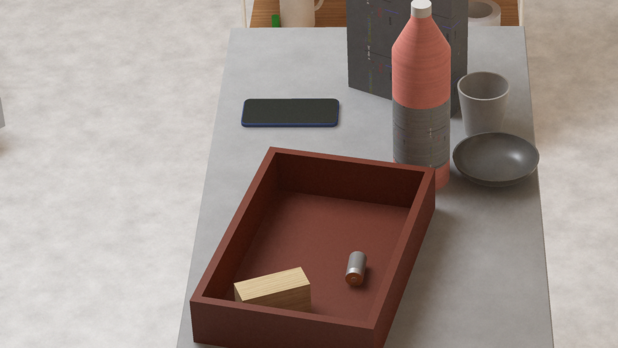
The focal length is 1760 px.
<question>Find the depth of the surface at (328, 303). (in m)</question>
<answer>About 2.5 meters.</answer>
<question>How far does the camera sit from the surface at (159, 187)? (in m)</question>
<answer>About 4.21 meters.</answer>
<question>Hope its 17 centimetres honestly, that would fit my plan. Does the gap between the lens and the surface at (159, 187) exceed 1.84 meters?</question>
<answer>Yes.</answer>
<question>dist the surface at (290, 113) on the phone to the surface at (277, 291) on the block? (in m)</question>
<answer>About 0.53 meters.</answer>
